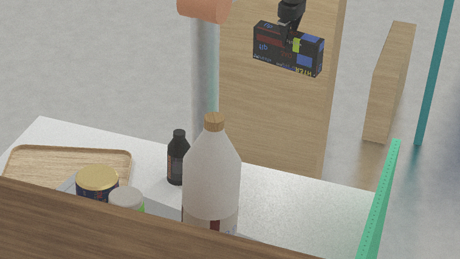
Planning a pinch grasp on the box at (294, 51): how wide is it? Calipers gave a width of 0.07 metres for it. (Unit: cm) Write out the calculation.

True size ≈ 7.0 cm (as stated)
There's nothing to calculate: the width is 7.0 cm.
